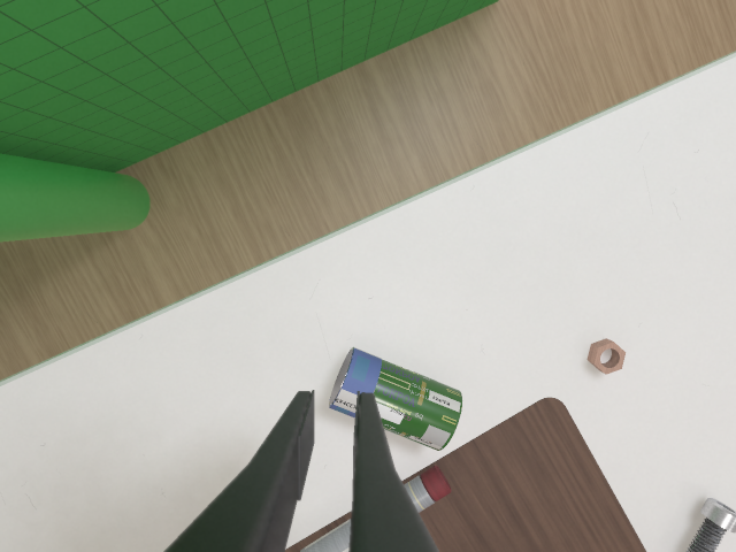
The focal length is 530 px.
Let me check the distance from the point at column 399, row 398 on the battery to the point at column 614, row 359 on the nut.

126 millimeters

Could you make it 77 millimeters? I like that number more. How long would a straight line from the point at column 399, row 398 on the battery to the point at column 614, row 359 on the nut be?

126 millimeters

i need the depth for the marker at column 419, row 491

284 millimeters

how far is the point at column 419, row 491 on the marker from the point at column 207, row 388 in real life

126 millimeters

